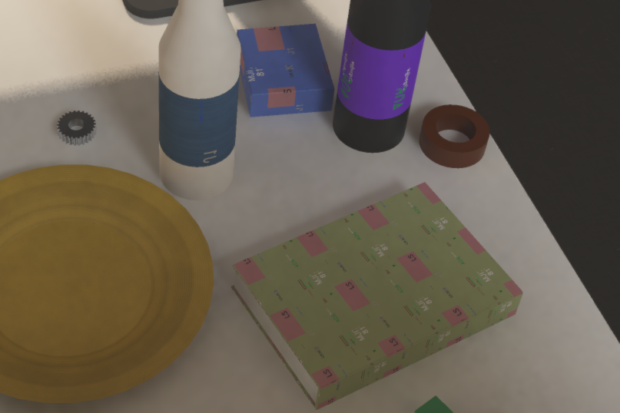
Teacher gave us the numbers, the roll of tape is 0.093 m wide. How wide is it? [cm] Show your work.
Real size: about 9.3 cm (your figure)
No estimate is needed, so the answer is 9.3 cm.
